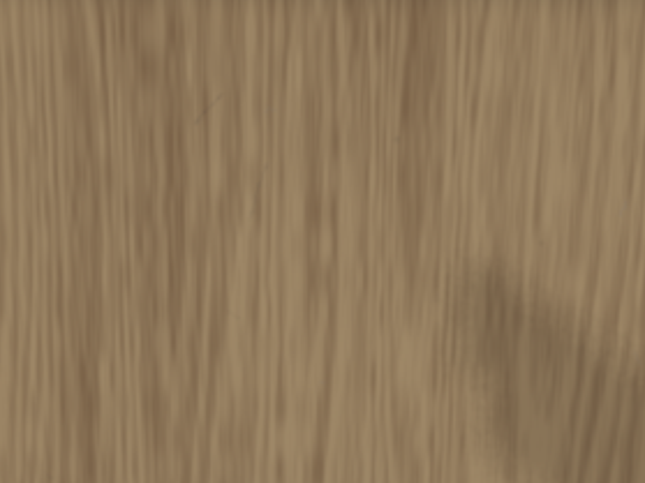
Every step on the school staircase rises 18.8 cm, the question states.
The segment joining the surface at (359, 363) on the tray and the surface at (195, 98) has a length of 7.2 cm.
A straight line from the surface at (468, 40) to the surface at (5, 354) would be 12.7 cm long.
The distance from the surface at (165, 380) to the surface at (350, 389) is 4.3 cm.
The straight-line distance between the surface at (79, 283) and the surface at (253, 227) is 4.1 cm.
